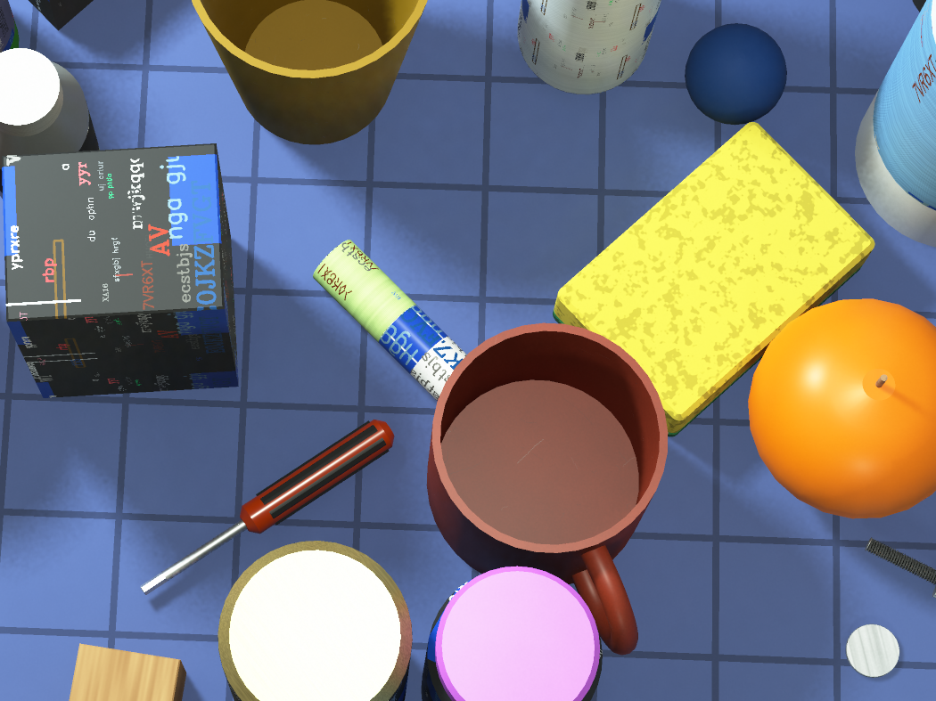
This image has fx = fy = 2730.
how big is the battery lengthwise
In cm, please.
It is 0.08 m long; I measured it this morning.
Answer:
It's 8 cm, as stated.
